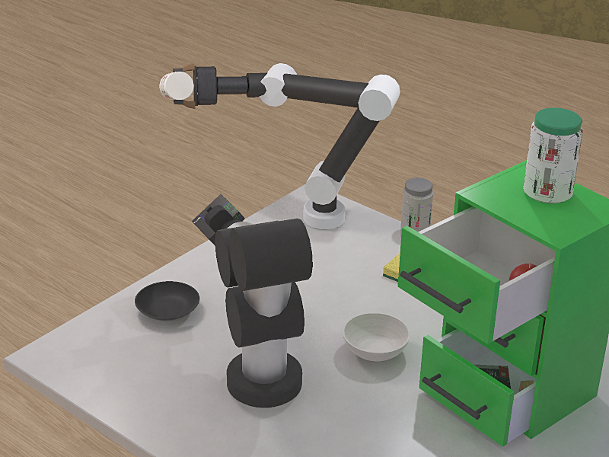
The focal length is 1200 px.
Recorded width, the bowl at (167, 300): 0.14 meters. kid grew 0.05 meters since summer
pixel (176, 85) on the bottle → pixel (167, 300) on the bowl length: 0.5 meters
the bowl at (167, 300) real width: 0.14 meters
